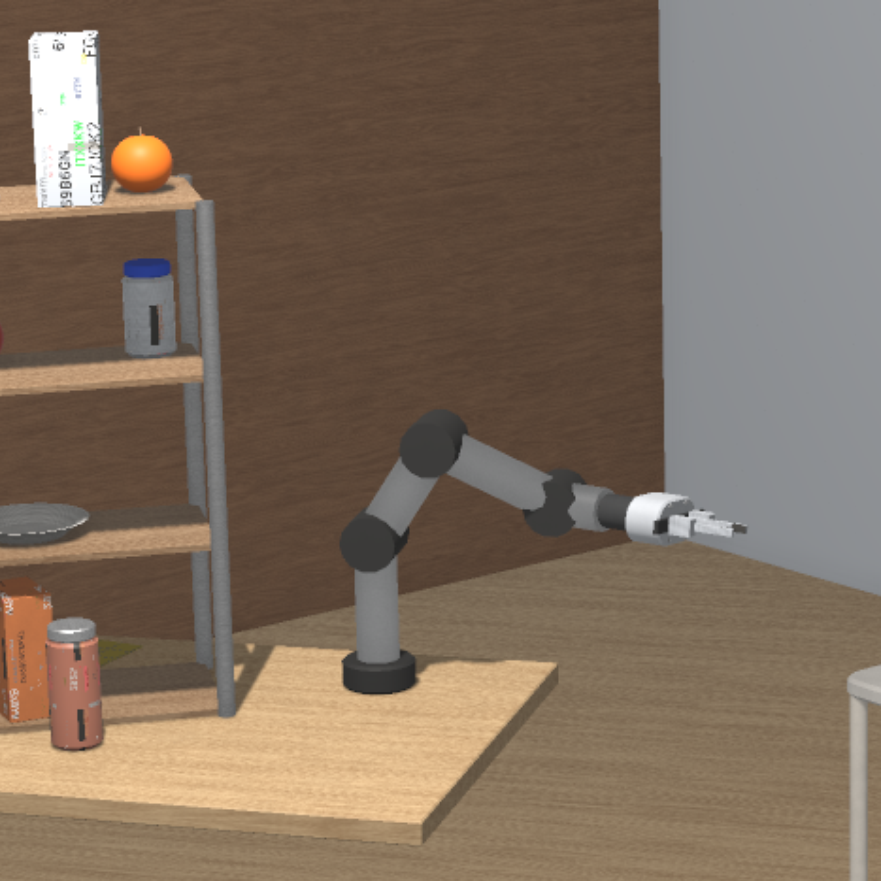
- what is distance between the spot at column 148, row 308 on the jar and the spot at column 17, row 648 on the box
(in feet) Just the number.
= 1.4
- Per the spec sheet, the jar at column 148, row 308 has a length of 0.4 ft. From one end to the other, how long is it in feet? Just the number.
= 0.4
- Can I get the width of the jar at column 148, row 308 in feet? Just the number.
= 0.2
